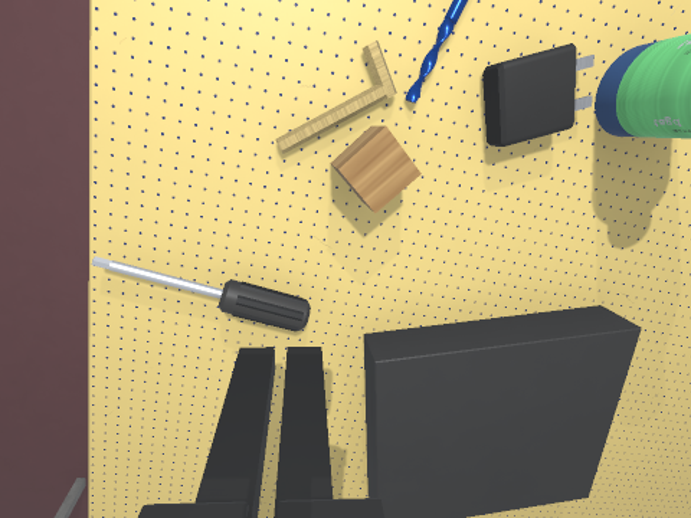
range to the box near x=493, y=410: 26.9 centimetres
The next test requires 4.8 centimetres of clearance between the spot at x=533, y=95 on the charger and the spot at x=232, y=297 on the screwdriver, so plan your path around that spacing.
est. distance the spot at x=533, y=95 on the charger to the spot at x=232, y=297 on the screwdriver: 21.2 centimetres
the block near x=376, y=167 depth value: 18.9 centimetres
